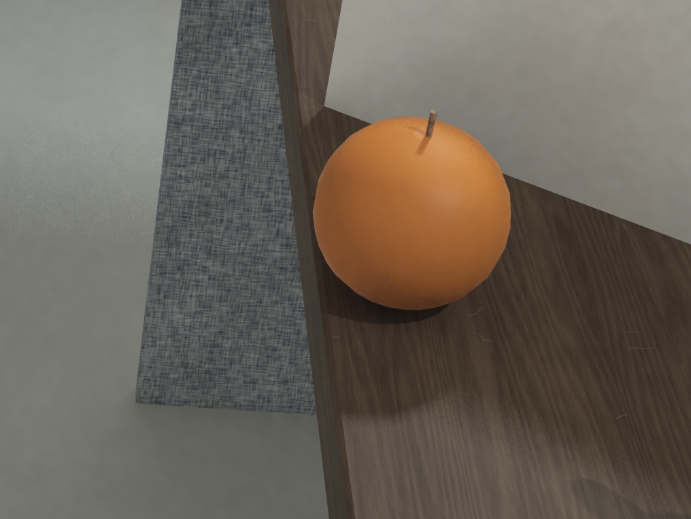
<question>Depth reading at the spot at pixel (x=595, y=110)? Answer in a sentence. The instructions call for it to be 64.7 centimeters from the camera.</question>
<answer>The camera is 74.2 centimeters from the spot at pixel (x=595, y=110).</answer>
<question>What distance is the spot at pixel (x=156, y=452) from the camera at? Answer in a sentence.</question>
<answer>I'd say 166.7 centimeters.</answer>
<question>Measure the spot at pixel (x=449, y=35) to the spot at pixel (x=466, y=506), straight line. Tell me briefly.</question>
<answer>roughly 23.7 centimeters</answer>
